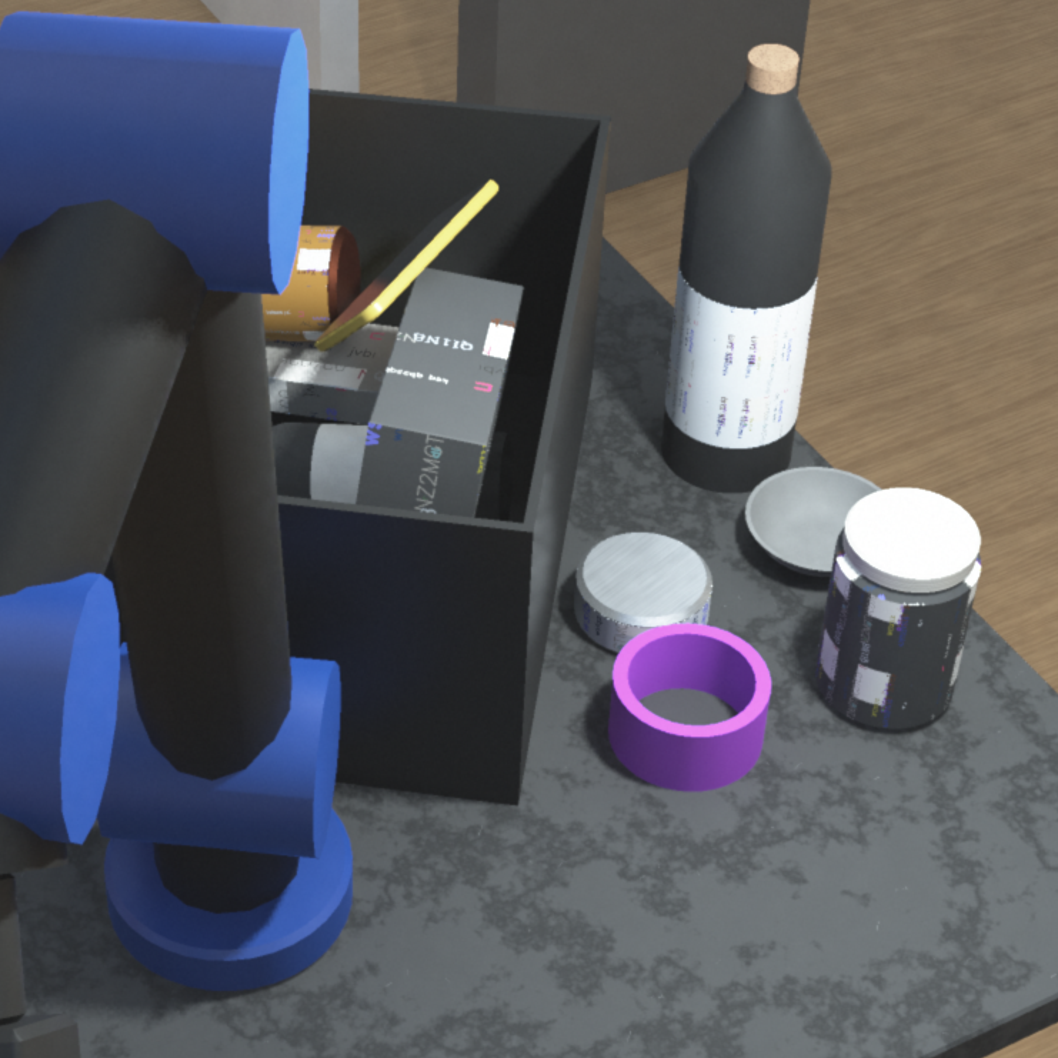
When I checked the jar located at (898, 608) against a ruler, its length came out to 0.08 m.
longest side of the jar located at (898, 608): 0.08 m
